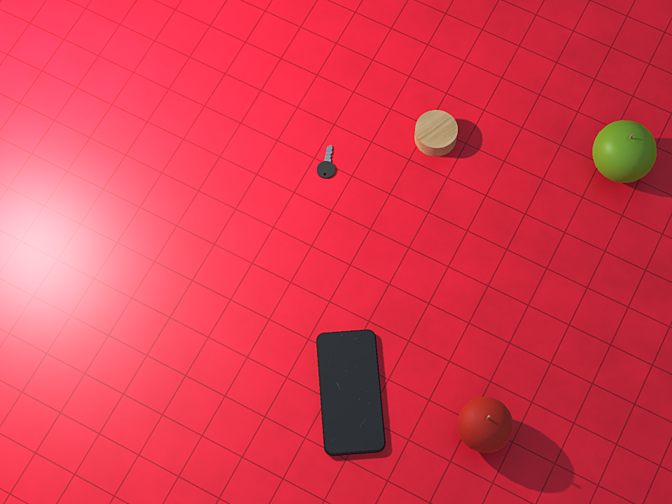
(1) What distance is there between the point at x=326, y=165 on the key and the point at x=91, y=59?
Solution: Around 0.34 meters, point to point.
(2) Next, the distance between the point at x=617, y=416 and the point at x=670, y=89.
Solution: Somewhere around 0.44 meters.
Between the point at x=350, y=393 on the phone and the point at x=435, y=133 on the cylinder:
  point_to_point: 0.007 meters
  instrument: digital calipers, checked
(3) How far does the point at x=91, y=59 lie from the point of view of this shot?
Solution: I'd estimate 1.62 meters.
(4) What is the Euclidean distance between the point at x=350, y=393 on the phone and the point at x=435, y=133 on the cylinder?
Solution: That 0.007 meters doesn't fit this picture. I'd estimate 0.35 meters.
